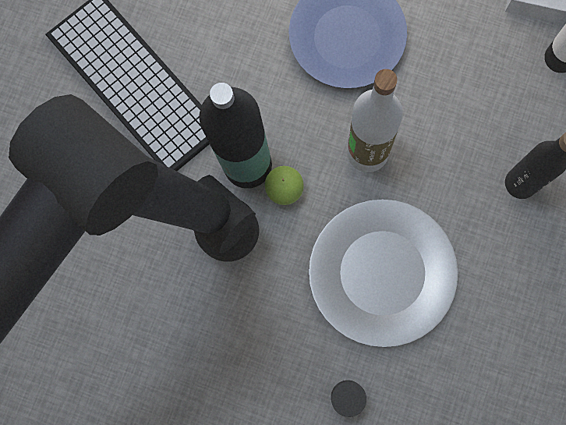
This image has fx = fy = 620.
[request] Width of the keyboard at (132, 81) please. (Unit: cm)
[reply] 12.9
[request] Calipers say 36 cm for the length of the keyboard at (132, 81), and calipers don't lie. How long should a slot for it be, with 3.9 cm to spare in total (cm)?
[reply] 39.9
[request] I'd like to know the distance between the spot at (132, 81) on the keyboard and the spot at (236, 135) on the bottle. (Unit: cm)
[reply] 37.5
